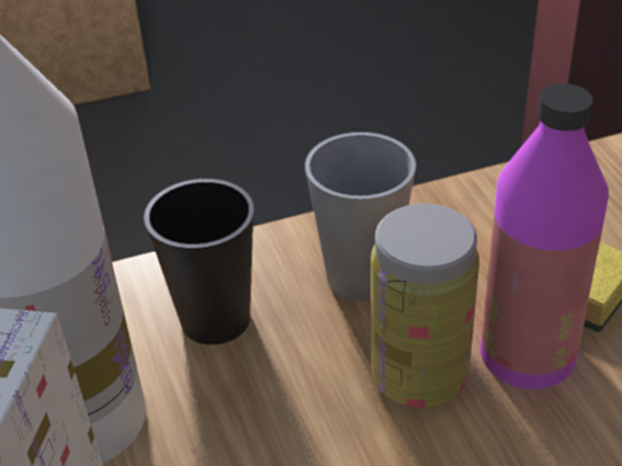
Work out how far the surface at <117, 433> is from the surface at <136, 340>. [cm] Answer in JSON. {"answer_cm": 10}
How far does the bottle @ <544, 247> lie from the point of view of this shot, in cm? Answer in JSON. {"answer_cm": 59.4}
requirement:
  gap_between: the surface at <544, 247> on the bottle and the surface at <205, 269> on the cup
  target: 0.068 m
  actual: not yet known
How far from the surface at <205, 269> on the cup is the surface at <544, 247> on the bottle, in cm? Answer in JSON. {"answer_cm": 22.2}
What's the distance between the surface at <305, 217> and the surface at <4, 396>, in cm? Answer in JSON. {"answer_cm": 40.9}
